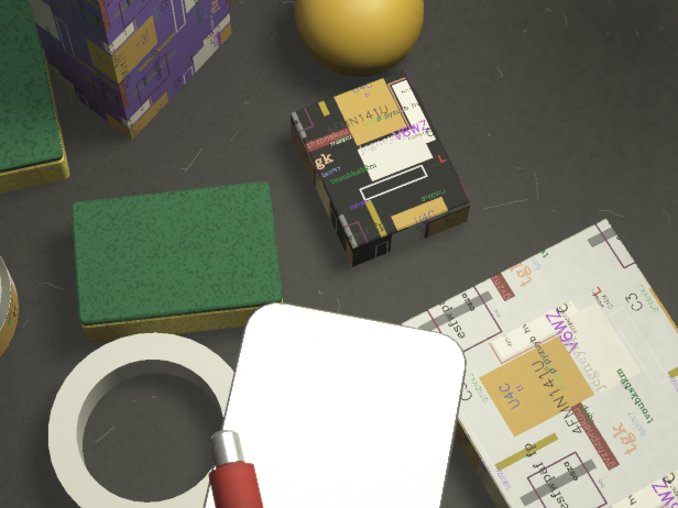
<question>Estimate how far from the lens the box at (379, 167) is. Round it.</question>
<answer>Looks like 94 centimeters.</answer>
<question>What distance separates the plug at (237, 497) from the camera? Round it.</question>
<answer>Roughly 60 centimeters from the viewpoint.</answer>
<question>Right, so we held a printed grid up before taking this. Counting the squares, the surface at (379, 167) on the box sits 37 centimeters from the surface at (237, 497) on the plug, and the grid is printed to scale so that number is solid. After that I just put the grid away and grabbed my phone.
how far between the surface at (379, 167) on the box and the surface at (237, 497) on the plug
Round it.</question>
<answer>37 centimeters, going by the figure you gave.</answer>
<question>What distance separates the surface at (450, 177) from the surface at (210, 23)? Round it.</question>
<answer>Straight line: 16 centimeters.</answer>
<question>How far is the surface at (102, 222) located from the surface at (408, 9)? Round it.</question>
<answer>I get 20 centimeters.</answer>
